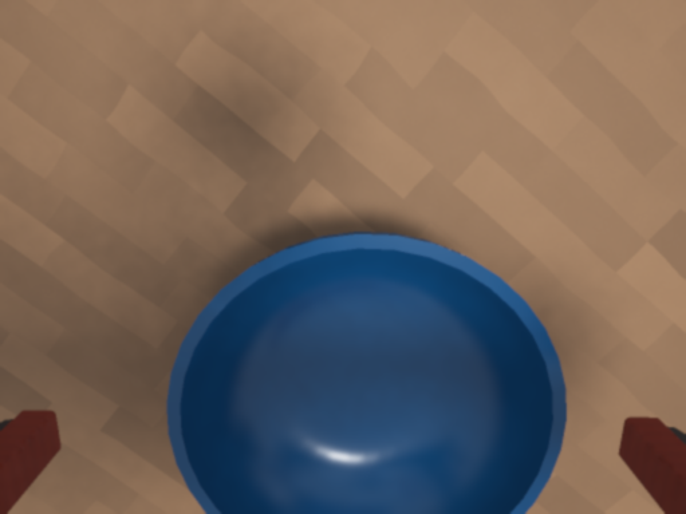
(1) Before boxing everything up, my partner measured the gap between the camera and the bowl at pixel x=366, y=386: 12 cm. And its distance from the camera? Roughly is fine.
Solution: 12 cm
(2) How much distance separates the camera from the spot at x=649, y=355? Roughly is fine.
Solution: 12 cm
